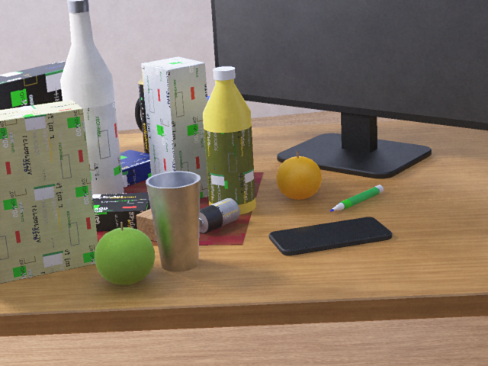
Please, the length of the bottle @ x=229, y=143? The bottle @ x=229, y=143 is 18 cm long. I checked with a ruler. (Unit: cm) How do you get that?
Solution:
True size ~ 18.0 cm (as stated)
There's nothing to calculate: the length is 18.0 cm.
